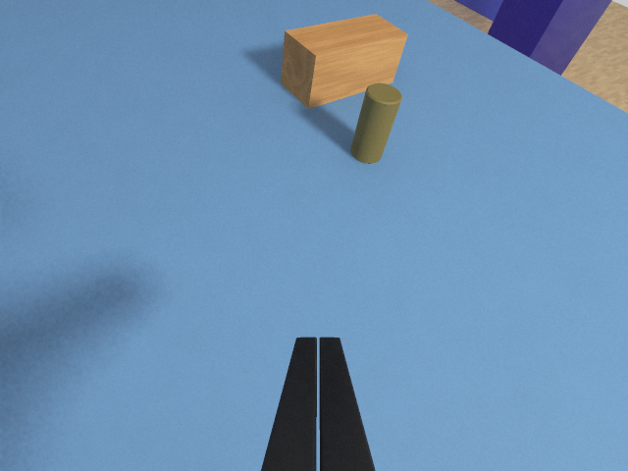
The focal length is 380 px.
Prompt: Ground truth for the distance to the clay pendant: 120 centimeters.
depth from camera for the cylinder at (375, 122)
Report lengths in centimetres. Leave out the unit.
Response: 26.4

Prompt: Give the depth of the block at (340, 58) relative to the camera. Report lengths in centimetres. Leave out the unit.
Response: 31

